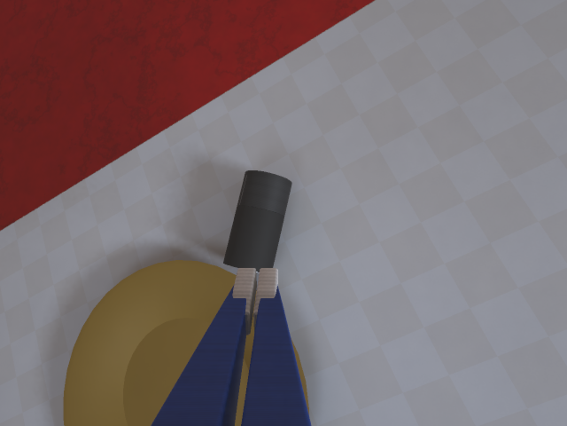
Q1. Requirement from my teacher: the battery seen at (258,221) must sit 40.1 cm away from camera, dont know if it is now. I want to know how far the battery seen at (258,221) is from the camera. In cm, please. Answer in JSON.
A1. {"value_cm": 17.7}

